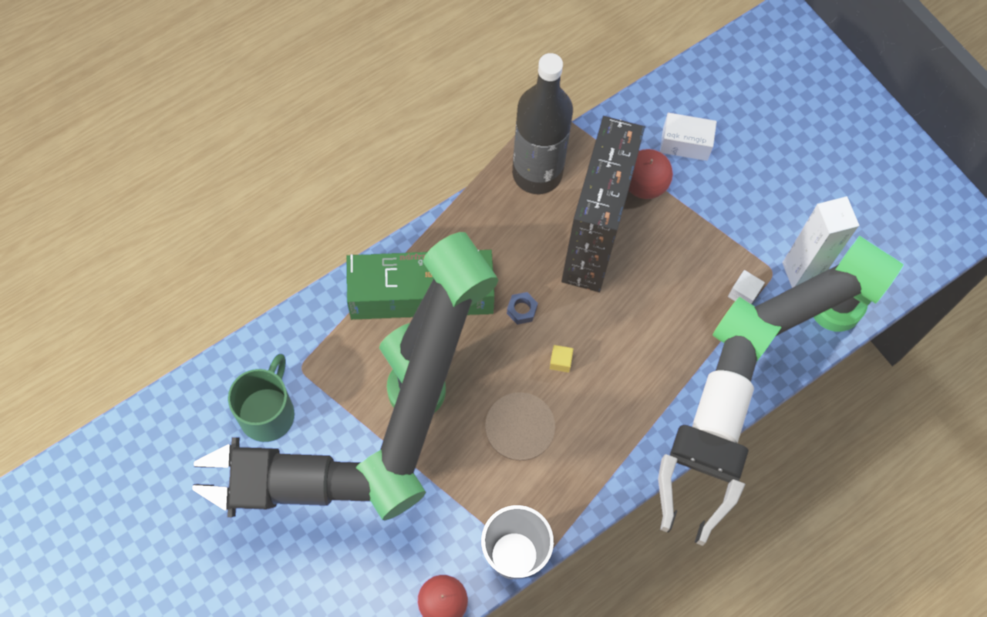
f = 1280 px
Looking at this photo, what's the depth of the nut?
1.82 metres
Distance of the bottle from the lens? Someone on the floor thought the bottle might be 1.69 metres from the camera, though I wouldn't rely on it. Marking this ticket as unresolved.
1.71 metres
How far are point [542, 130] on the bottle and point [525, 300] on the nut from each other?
0.25 metres
